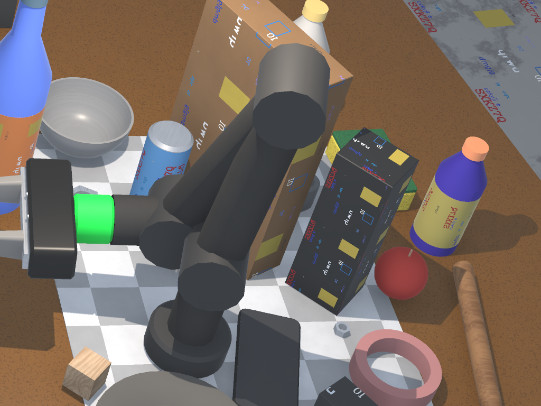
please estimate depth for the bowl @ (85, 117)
~2.12m
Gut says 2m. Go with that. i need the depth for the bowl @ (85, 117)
~2.12m
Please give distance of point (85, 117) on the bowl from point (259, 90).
~0.54m
